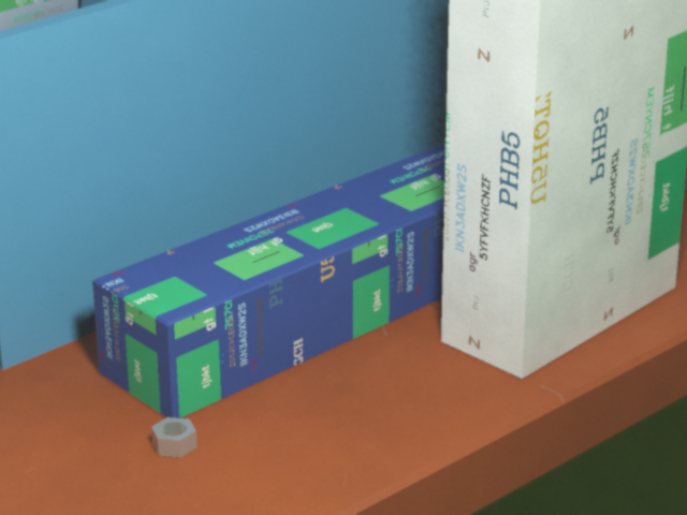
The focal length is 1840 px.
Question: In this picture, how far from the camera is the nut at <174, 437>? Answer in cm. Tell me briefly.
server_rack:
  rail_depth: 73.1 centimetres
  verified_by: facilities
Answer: Depth: 59.2 cm.

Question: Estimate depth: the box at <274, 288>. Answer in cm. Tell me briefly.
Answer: Roughly 62.3 cm.

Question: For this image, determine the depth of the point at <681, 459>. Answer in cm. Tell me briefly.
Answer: I'd estimate 143.5 cm.

